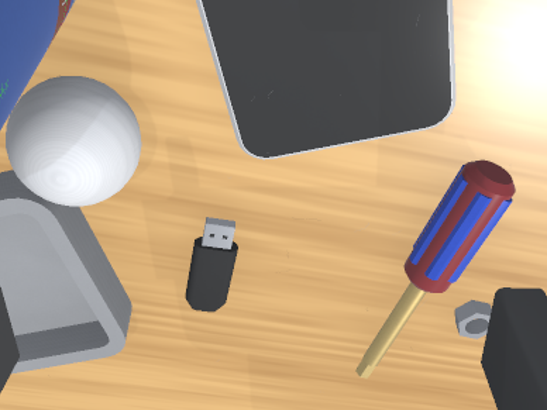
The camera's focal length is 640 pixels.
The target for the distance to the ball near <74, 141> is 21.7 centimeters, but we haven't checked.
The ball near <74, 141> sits 19.3 centimeters from the camera.
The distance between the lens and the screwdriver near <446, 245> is 24.7 centimeters.
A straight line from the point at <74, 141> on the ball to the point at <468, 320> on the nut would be 19.2 centimeters long.
